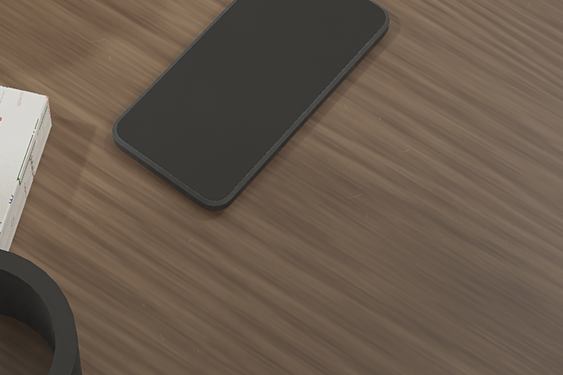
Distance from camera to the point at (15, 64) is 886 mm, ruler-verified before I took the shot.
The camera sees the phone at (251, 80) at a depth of 878 mm.
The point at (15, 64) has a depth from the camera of 886 mm.
